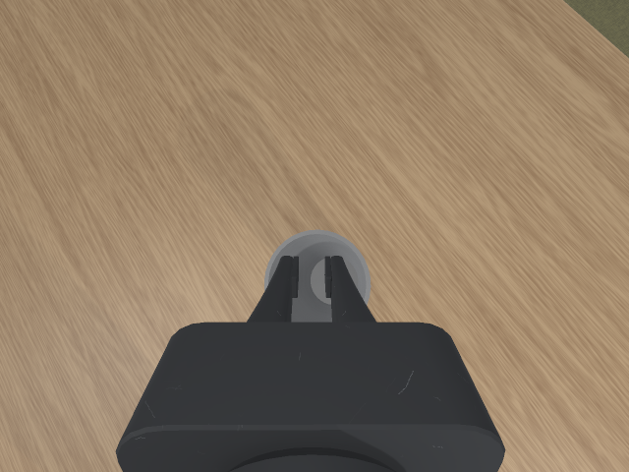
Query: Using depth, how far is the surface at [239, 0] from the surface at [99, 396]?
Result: 454 millimeters
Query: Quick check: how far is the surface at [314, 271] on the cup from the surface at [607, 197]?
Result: 257 millimeters
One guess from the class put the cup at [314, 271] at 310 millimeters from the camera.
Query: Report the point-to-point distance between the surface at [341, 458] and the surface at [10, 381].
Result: 480 millimeters
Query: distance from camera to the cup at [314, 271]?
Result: 314 millimeters
